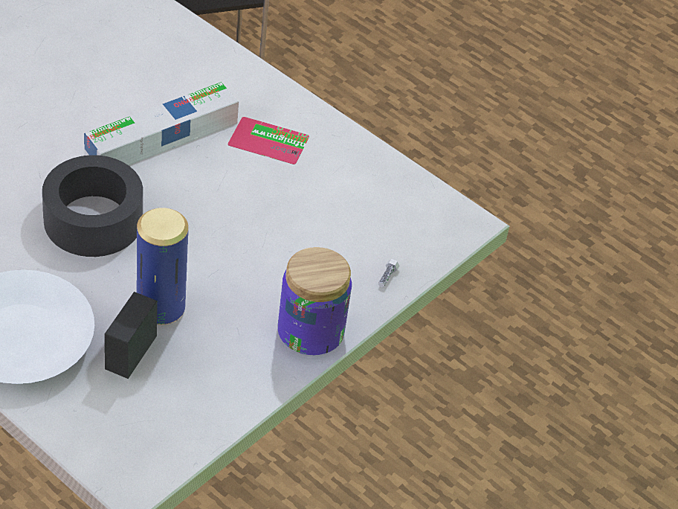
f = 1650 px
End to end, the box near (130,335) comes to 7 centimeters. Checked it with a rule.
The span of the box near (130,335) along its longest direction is 7 centimeters.
